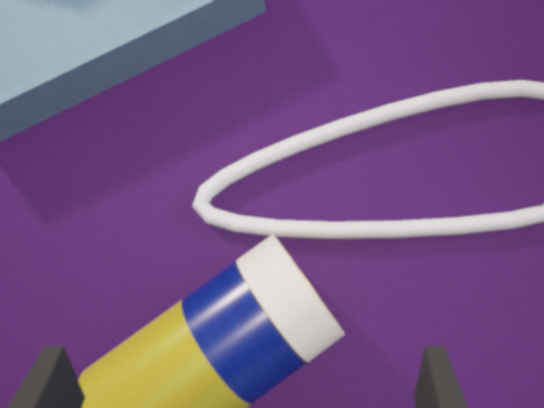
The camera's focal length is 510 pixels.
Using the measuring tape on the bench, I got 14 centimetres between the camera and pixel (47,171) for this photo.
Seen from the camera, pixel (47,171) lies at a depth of 14 centimetres.
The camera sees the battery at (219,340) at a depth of 10.1 centimetres.
